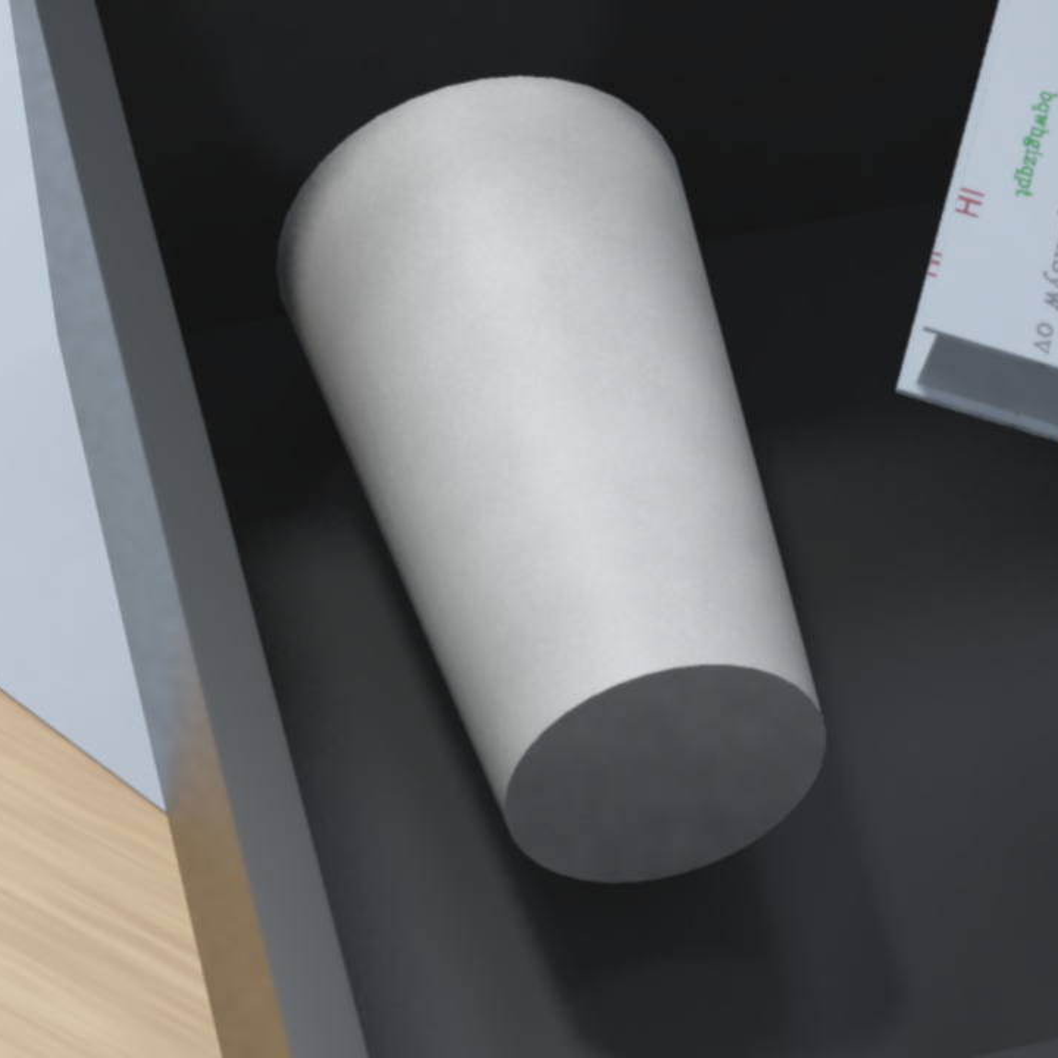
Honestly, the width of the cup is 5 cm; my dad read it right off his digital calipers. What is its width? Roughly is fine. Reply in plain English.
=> The cup measures 5 cm across.
